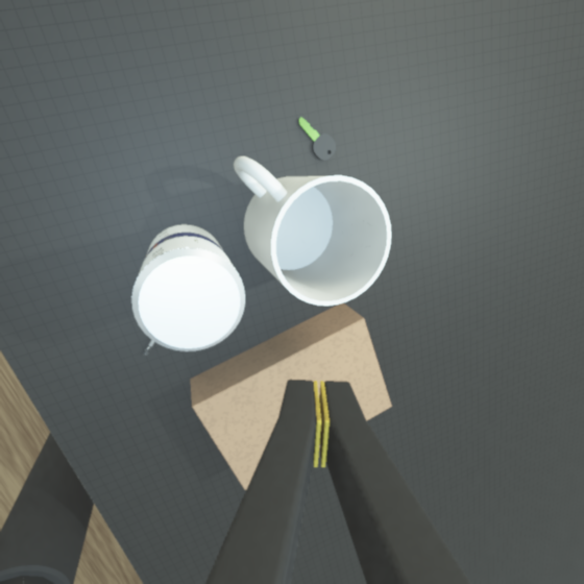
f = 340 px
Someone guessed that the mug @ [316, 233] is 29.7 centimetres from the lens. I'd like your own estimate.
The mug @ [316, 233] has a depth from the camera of 34.3 centimetres.
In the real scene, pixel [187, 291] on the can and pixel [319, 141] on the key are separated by 20 centimetres, point to point.
